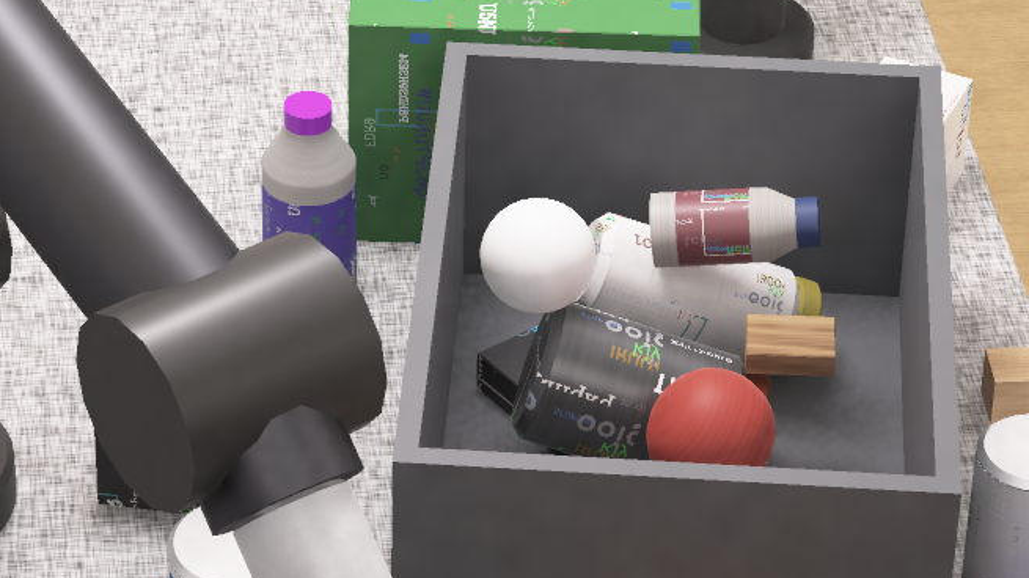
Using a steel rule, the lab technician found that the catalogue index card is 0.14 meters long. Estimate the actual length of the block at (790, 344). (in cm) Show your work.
Distance ≈ 233.5 cm
Edge pixels: (744, 343), (834, 347)
Size in the image = √((834 - 744)² + (347 - 343)²) = 90 px
Focal length ≈ 4040 px
True size = distance × size in the image / focal length = 233.5 × 90 / 4040 = 5.2 cm
